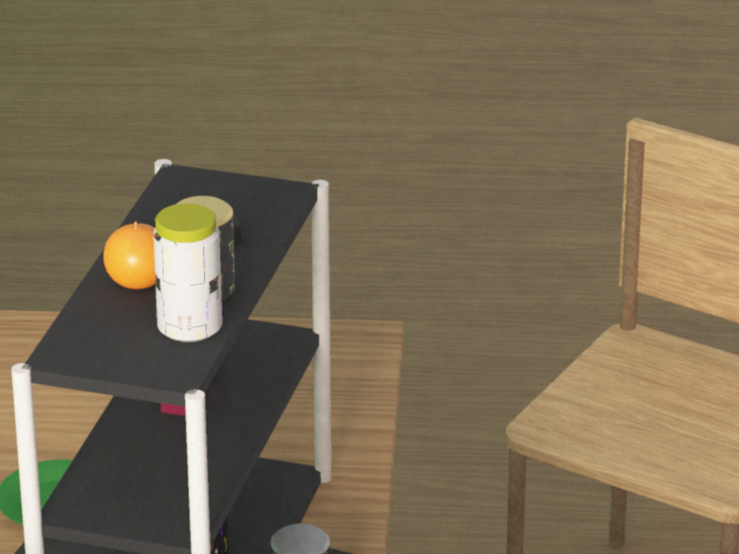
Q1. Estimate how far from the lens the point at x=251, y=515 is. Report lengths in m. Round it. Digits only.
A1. 3.9

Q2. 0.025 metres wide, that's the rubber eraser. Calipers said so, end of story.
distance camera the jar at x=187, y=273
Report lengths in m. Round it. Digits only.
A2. 3.4

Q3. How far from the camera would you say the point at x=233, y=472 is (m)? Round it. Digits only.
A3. 3.6

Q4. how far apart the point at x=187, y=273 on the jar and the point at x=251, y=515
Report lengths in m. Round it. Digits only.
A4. 0.6

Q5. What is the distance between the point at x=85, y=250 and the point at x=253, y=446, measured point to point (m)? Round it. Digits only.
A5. 2.6

